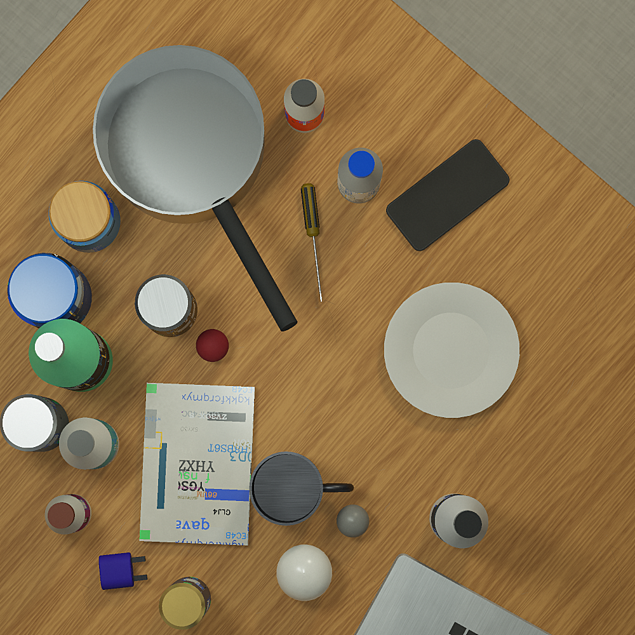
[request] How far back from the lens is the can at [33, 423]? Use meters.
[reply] 2.36 m
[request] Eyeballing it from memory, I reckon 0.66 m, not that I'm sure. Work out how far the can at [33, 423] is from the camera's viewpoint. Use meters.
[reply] 2.36 m
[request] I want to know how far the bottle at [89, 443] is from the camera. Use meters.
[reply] 2.33 m
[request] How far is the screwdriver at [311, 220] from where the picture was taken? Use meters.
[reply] 2.48 m
